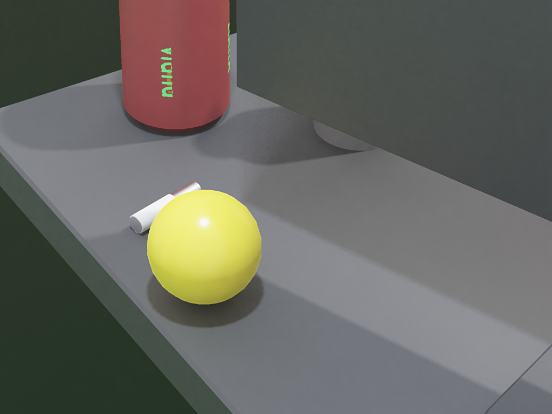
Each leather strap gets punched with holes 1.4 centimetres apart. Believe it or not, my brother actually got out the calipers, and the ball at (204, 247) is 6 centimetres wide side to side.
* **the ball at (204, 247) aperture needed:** 6 centimetres
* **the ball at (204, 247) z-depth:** 99 centimetres
